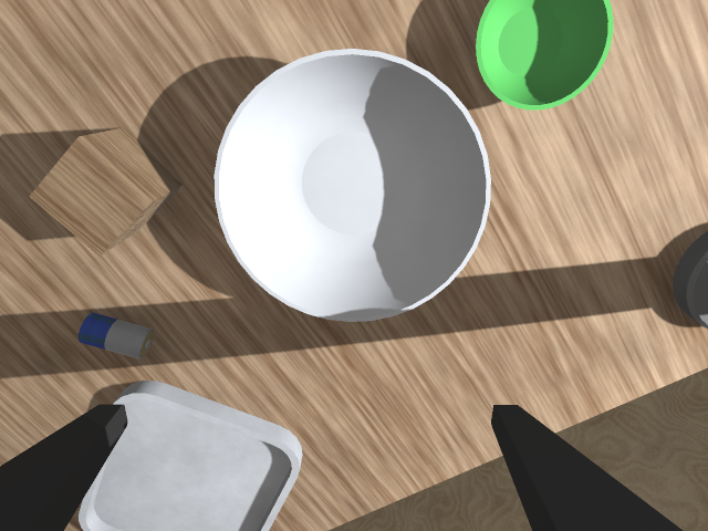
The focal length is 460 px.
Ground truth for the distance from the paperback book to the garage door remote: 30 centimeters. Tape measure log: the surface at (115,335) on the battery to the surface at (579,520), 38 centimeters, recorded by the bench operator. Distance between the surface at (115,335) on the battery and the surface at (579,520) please 38 centimeters
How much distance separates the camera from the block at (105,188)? 29.4 centimeters from the camera.
